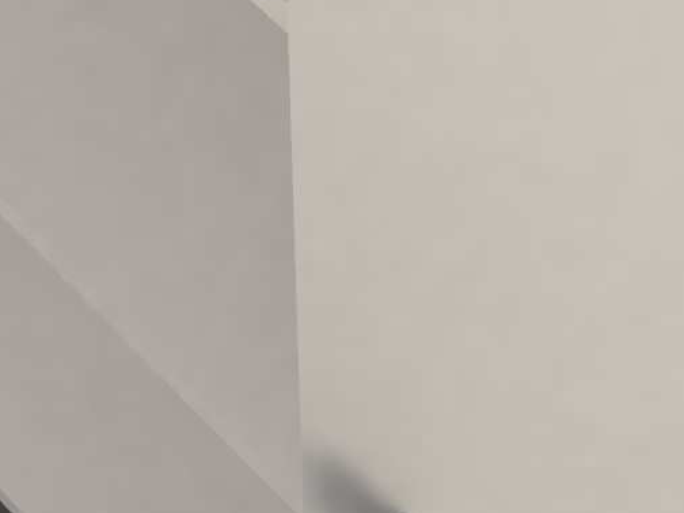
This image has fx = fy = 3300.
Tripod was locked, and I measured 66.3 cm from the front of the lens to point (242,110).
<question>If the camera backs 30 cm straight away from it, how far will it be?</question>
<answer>96.3 cm</answer>
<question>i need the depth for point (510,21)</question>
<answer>39.2 cm</answer>
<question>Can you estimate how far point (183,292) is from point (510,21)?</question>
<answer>25.6 cm</answer>
